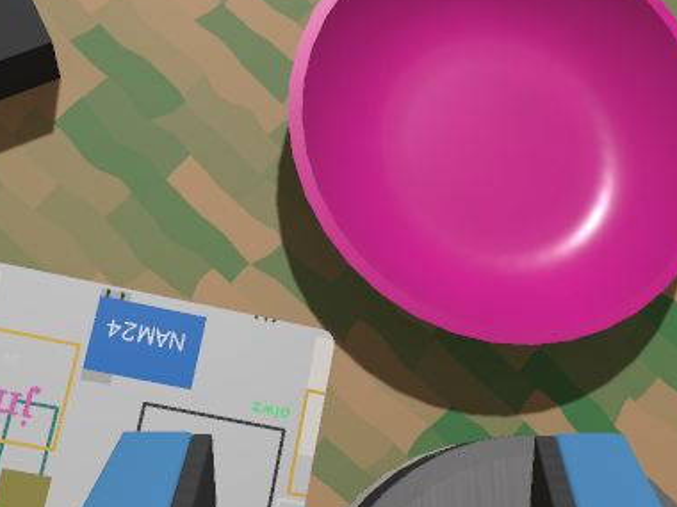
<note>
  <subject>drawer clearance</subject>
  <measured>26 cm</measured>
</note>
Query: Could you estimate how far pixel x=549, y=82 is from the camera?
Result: ~25 cm
